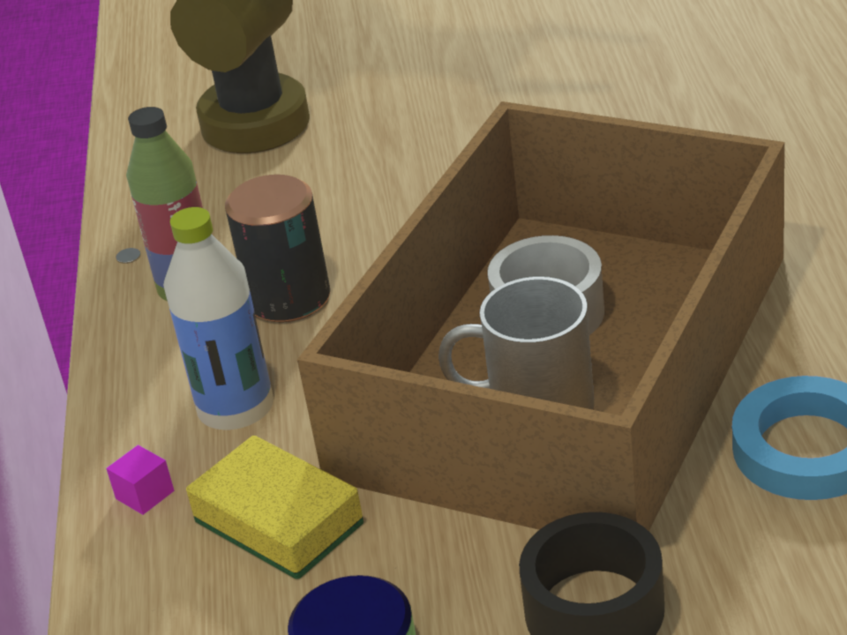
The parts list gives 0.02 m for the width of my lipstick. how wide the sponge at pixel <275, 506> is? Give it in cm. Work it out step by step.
Distance ≈ 129.8 cm
Opposite edges: (248, 551), (300, 459)
Size in pixels = sqrt((300 - 248)^2 + (551 - 459)^2) = 106 px
Focal length ≈ 1750 px
Actual size = distance * size in pixels / focal length = 129.8 * 106 / 1750 = 7.9 cm
